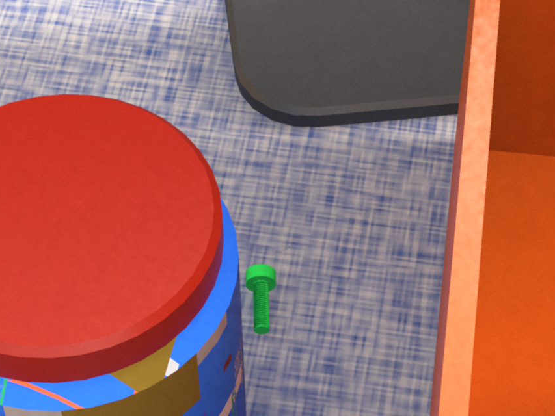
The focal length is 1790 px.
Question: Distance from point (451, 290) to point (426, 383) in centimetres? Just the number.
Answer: 19

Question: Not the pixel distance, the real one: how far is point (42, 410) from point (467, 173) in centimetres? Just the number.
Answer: 12.4

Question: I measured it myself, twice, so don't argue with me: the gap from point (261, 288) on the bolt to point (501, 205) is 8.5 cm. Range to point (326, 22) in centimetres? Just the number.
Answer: 61.9

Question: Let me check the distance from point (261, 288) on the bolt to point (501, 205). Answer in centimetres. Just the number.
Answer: 8.5

